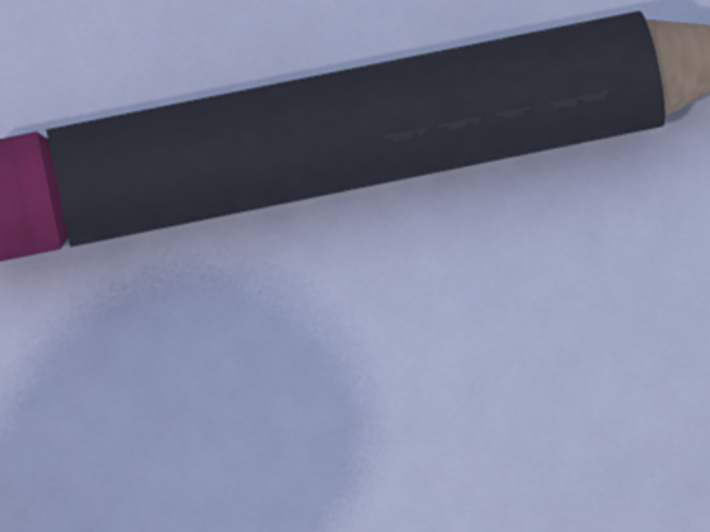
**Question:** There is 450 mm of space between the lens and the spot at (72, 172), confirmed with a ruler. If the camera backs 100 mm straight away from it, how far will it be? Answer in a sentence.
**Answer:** It works out to 550 mm.

